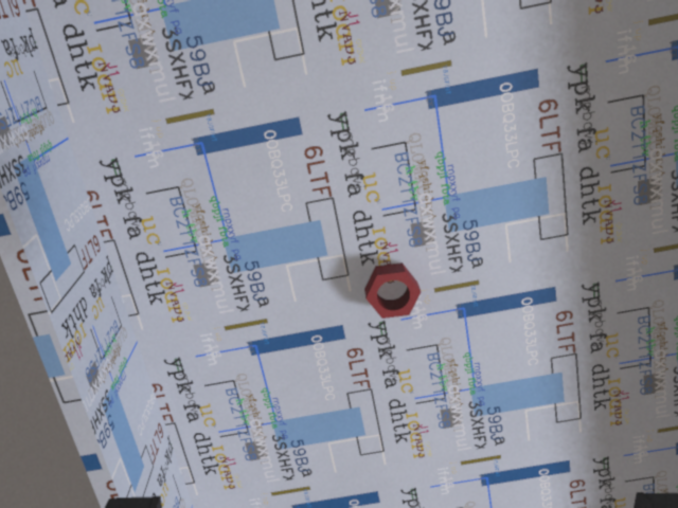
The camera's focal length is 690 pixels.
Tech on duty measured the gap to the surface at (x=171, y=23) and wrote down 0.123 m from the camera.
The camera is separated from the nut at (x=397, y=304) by 0.142 m.
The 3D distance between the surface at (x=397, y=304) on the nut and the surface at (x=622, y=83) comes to 0.06 m.
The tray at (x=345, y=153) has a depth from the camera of 0.133 m.
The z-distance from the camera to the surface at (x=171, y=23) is 0.123 m.
